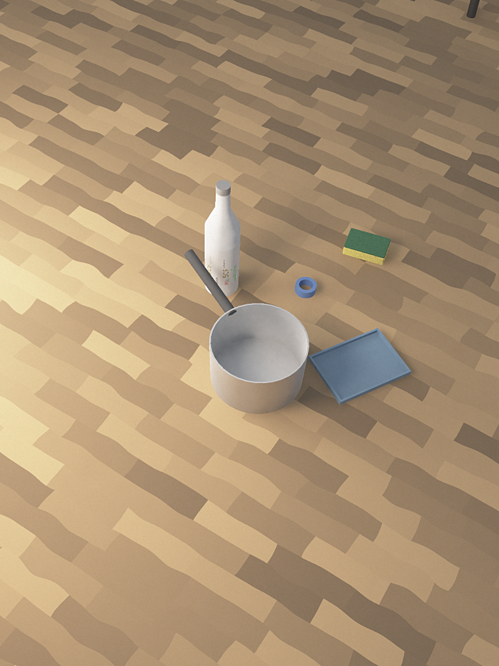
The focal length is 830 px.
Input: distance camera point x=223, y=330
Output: 1.73 meters
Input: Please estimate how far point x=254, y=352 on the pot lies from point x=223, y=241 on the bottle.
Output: 0.24 meters
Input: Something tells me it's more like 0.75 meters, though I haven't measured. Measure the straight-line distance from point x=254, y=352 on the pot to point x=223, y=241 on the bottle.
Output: 0.24 meters
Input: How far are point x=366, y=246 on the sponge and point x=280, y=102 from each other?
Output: 0.6 meters
